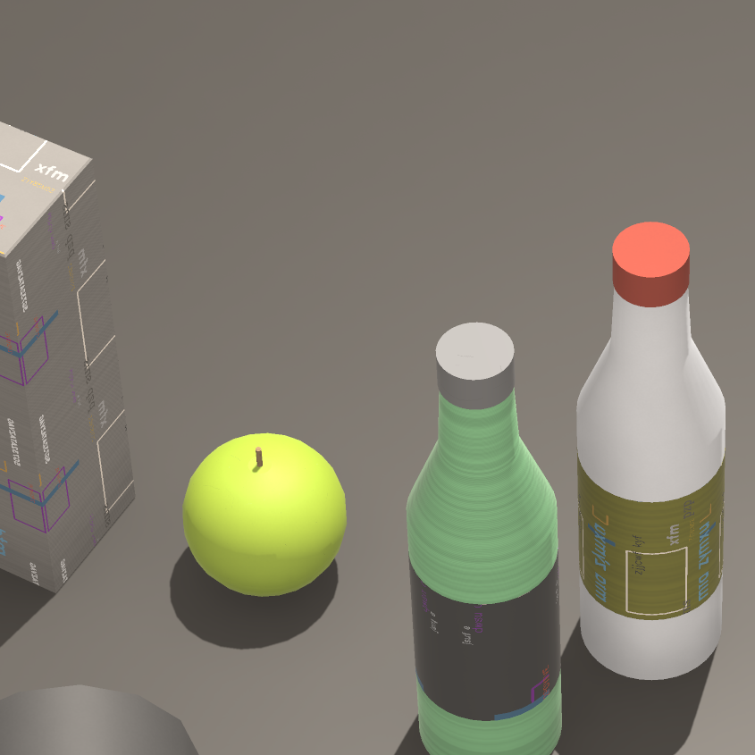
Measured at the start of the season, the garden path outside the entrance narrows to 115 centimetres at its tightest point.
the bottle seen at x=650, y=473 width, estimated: 6 centimetres.
